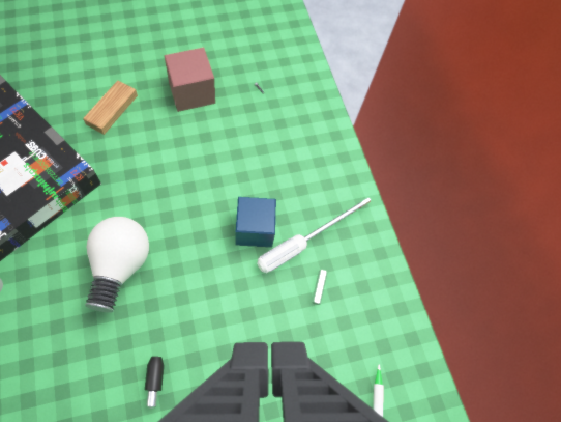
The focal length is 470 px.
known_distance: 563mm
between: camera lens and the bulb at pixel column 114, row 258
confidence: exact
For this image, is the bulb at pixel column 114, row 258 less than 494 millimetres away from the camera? nope
